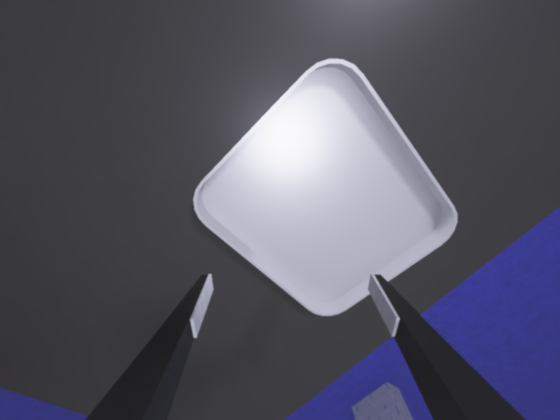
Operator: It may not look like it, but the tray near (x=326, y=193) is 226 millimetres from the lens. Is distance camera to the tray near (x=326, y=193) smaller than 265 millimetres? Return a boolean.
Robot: true
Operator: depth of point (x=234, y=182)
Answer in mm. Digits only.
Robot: 218
